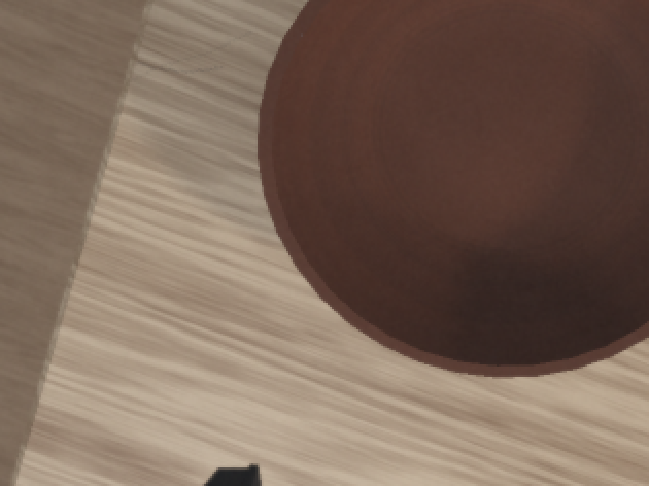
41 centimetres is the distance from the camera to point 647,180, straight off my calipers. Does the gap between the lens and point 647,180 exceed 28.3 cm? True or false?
True.
